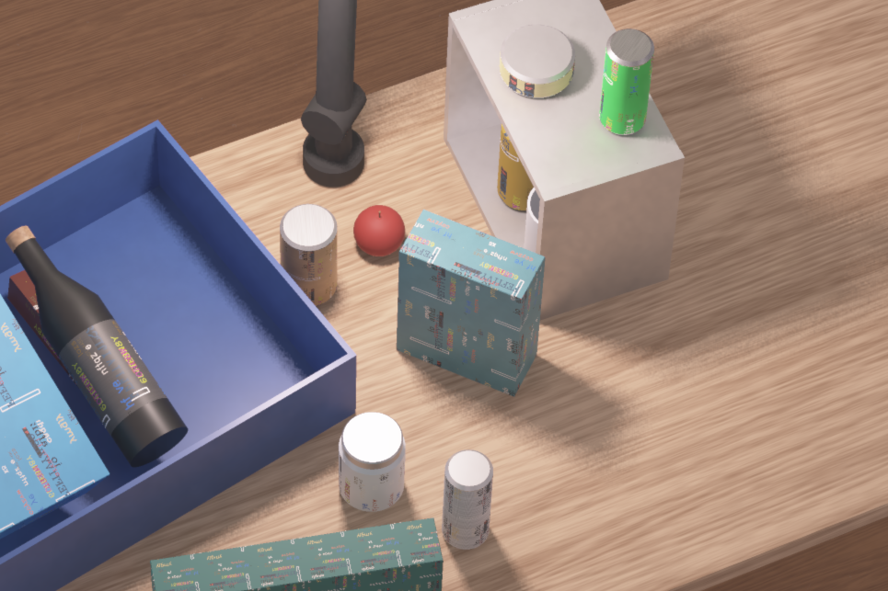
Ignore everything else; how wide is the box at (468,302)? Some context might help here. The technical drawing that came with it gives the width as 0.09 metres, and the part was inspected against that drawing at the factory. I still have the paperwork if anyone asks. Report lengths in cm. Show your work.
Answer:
Physical size = 9.0 cm (given)
There's nothing to calculate: the width is 9.0 cm.
